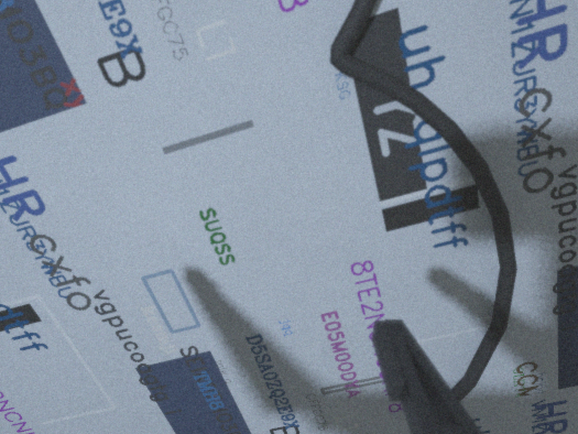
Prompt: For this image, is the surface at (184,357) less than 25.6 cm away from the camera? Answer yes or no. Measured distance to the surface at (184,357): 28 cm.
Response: no

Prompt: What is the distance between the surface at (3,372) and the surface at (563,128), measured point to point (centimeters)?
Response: 35.7 cm

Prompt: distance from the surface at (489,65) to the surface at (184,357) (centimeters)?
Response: 23.5 cm

